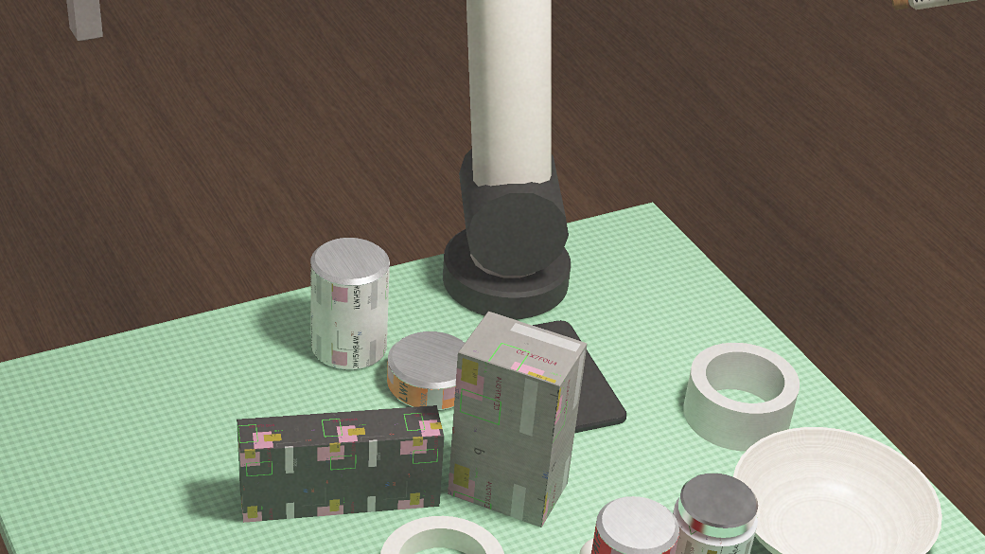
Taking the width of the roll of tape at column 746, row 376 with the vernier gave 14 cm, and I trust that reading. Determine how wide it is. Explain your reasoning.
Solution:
Real size = 14.0 cm (given)
So the width is 14.0 cm.
